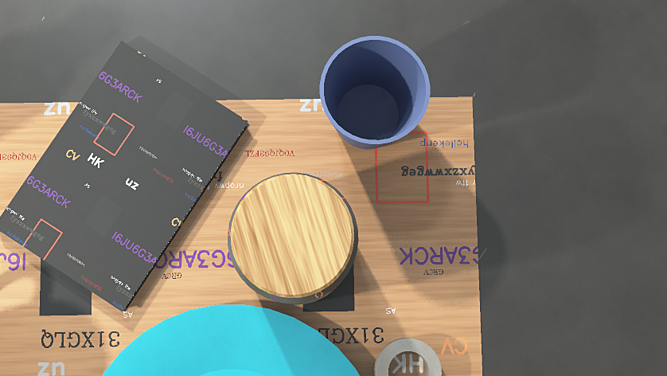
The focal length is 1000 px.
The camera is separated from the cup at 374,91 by 83 cm.
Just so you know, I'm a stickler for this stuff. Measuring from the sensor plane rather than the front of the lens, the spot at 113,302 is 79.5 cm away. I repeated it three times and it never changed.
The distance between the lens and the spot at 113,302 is 79.5 cm.
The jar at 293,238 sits 66.4 cm from the camera.
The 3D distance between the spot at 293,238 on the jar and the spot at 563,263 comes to 26.7 cm.
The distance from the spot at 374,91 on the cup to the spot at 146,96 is 18.9 cm.
